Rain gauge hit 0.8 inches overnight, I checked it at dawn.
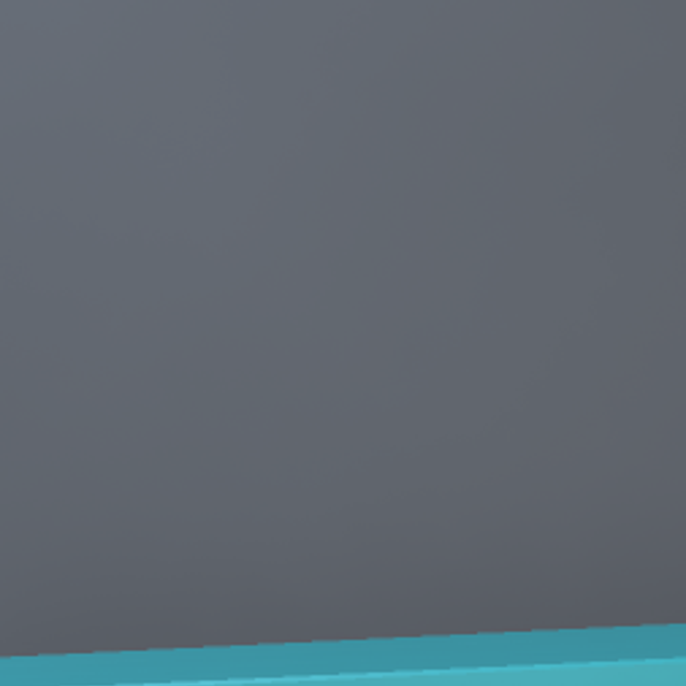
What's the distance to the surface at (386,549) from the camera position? around 7.7 inches
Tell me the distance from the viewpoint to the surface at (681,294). around 7.9 inches
